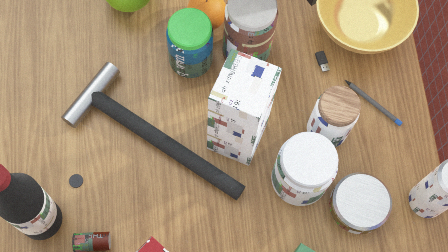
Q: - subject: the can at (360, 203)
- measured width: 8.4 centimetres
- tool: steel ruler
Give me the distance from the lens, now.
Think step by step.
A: True span = 8.4 cm (given)
Edge pixels: (338, 182), (383, 224)
Apparent span = √((383 - 338)² + (224 - 182)²) = 62 px
Focal length ≈ 650 px
Depth = focal length · true span / apparent span = 650 · 8.4 / 62 = 88.1 cm
